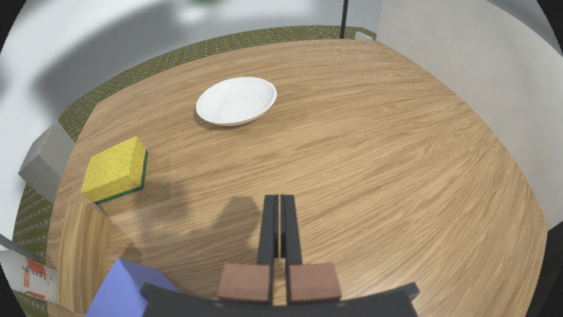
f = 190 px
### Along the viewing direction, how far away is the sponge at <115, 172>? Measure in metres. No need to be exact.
0.15 m

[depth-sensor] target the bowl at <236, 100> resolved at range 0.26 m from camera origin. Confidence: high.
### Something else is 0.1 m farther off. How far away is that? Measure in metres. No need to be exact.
0.36 m

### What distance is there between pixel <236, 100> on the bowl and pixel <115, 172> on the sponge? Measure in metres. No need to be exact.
0.19 m

